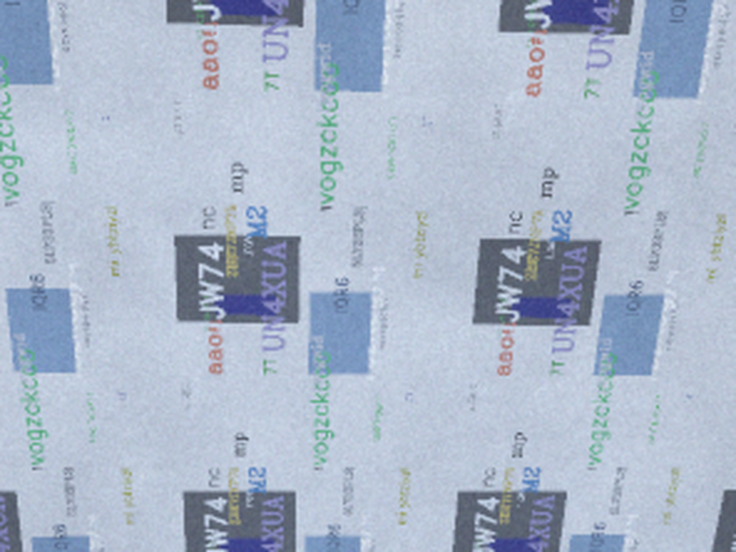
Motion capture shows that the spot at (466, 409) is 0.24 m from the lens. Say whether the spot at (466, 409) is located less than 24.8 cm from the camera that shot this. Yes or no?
Yes.
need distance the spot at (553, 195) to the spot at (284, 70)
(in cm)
6.4 cm.
